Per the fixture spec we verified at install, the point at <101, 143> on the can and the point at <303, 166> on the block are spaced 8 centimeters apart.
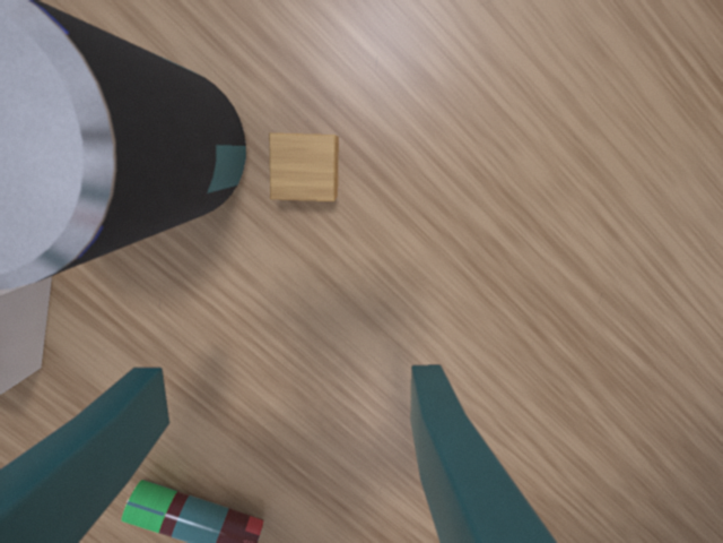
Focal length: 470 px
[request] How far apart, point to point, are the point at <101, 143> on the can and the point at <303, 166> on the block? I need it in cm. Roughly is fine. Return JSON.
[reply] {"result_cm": 8}
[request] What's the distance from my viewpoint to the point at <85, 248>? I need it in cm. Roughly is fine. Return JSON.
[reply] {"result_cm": 9}
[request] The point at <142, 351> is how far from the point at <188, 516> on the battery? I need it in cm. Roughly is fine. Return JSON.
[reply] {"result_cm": 7}
